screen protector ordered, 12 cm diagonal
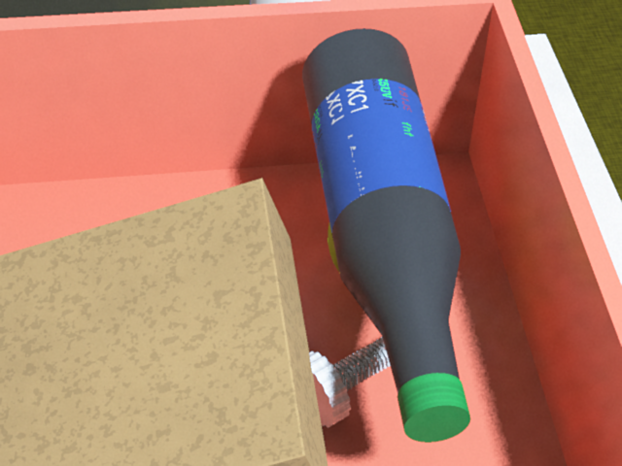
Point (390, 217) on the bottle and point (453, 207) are 18.8 cm apart.
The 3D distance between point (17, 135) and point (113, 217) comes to 7.4 cm.
